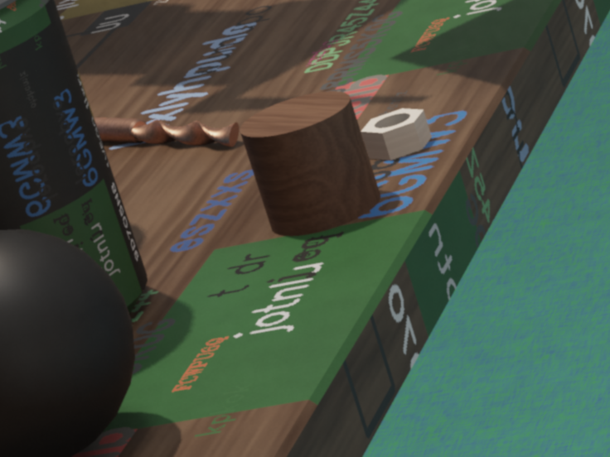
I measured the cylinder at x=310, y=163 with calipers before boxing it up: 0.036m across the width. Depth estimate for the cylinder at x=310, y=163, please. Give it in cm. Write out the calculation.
Physical span: about 3.6 cm (given)
Edges: (256, 181), (365, 146)
Apparent span = sqrt((365 - 256)^2 + (181 - 146)^2) = 114 px
Focal length: about 3150 px
Depth = focal length * physical span / apparent span = 3150 * 3.6 / 114 = 99.5 cm
